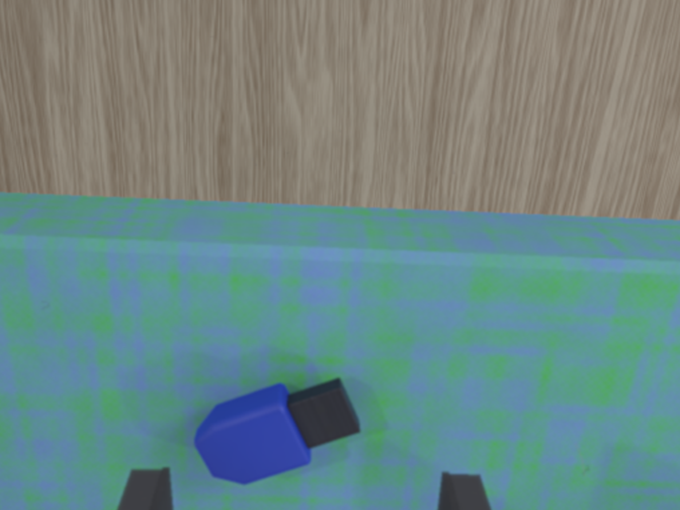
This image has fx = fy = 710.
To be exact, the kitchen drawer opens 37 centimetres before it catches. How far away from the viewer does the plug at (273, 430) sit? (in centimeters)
14.2 centimetres
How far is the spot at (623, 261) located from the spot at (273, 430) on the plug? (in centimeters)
7.8 centimetres
